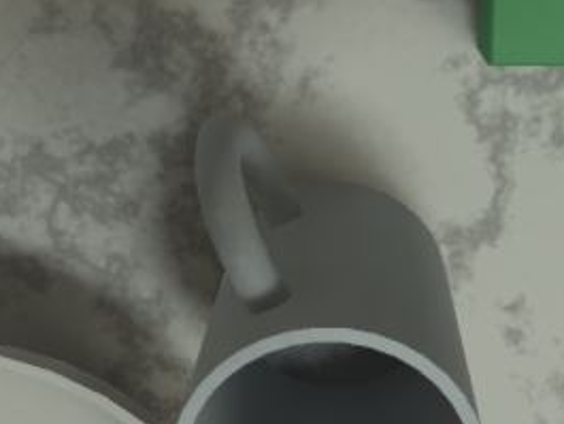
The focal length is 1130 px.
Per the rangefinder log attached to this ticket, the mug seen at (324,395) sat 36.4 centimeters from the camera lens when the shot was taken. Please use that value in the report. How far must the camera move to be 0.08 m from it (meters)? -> 0.284 m
